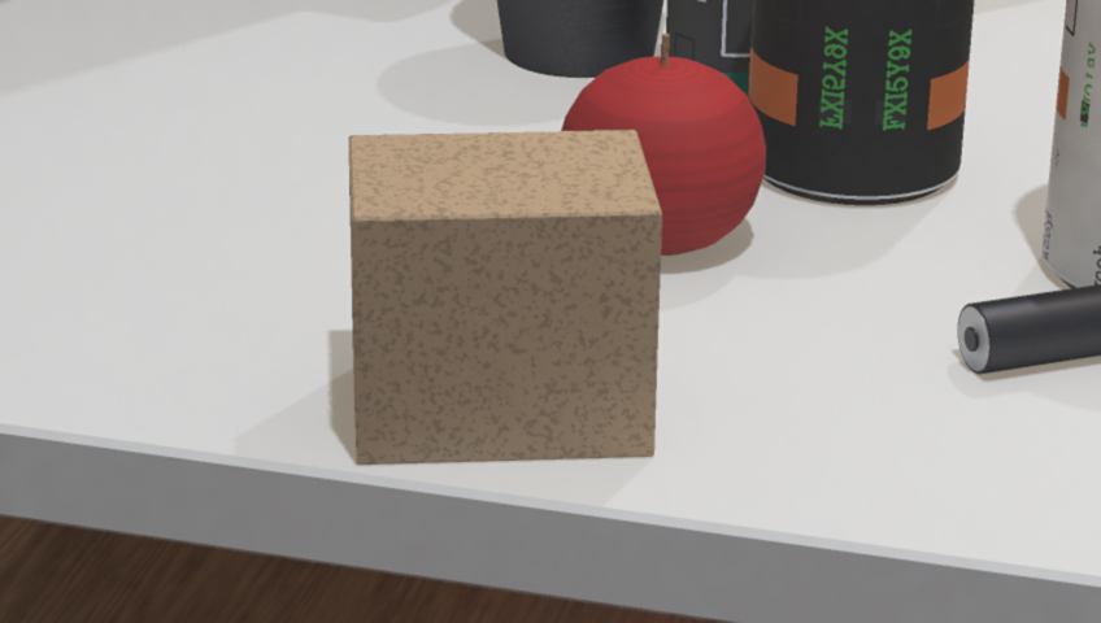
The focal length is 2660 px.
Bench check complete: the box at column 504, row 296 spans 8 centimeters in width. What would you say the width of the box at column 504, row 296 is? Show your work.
Real span ≈ 8.0 cm, as given
So the width is 8.0 cm.
